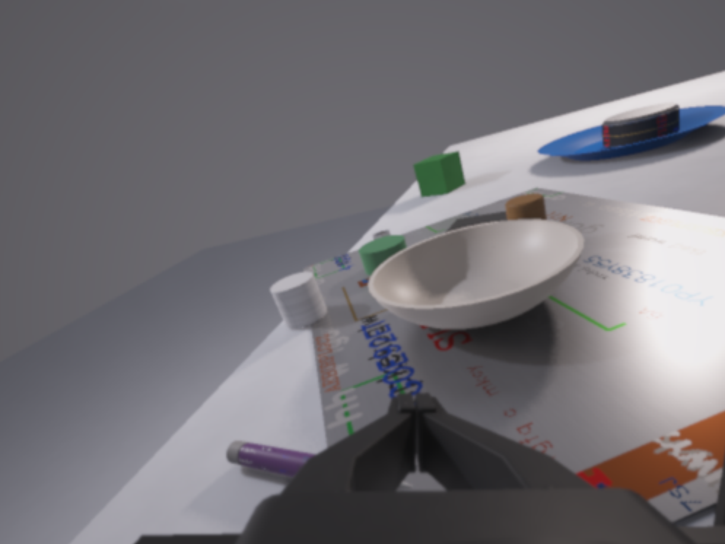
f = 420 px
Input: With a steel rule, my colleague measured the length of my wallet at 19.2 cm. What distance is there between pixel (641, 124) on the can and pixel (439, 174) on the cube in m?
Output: 0.248 m
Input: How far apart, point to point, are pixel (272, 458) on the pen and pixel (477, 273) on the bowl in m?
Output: 0.189 m
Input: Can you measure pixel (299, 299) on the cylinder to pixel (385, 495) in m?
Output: 0.254 m
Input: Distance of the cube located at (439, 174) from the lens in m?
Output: 0.597 m
